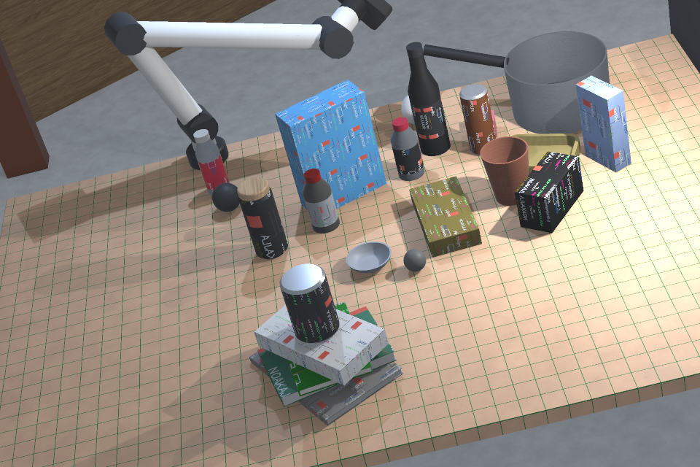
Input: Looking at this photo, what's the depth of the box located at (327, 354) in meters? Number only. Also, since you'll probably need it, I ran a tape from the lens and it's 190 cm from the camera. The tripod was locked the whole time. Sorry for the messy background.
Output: 1.9
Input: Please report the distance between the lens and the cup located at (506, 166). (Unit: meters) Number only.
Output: 2.15
